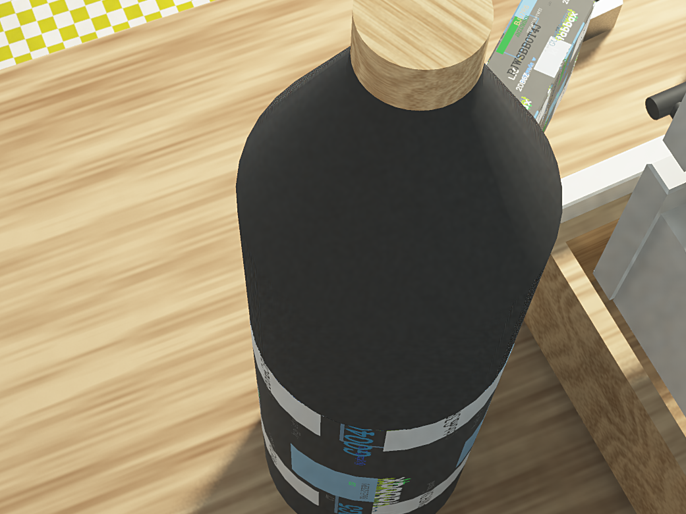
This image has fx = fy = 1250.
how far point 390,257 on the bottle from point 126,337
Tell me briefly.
~0.287 m
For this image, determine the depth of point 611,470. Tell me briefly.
Looks like 0.543 m.
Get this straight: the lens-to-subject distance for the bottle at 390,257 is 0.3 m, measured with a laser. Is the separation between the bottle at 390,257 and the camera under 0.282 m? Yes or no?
No
